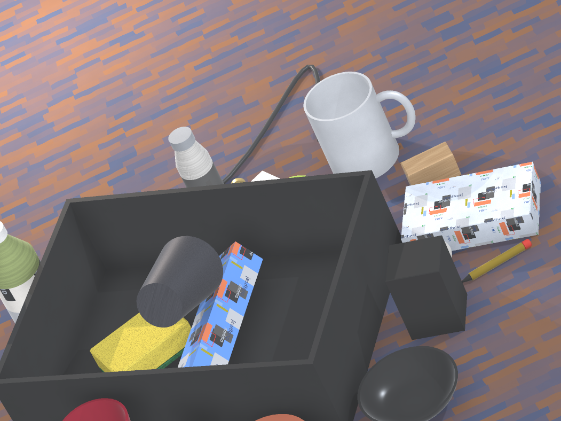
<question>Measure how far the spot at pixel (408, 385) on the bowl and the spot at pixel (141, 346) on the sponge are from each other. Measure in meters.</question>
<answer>0.34</answer>
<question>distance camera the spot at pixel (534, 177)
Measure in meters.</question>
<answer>3.15</answer>
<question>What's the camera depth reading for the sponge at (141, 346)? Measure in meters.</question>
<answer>3.16</answer>
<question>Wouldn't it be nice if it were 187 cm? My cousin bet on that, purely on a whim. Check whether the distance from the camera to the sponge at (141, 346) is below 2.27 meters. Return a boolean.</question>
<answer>false</answer>
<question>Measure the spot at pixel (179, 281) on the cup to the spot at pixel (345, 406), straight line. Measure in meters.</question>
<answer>0.24</answer>
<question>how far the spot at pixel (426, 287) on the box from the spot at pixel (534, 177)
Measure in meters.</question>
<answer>0.24</answer>
